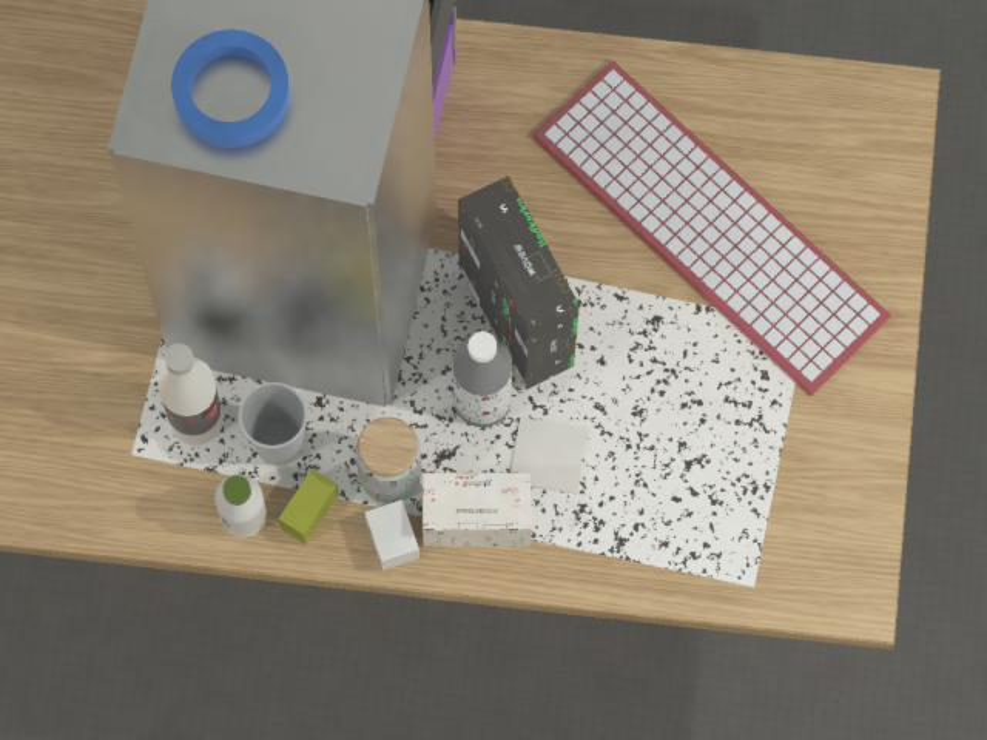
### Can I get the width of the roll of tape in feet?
approximately 0.4 feet

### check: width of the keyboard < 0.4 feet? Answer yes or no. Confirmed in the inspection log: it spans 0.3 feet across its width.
yes

